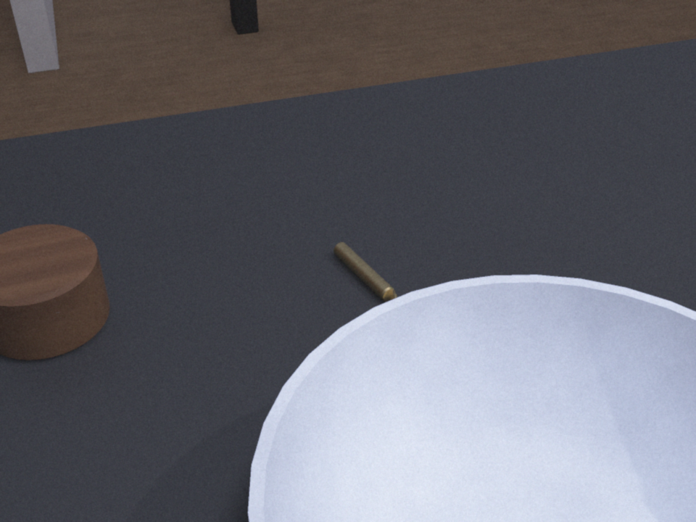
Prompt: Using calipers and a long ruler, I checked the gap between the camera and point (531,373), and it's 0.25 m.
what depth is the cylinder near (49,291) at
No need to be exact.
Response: 0.27 m.

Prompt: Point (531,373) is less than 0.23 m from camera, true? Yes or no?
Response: No.

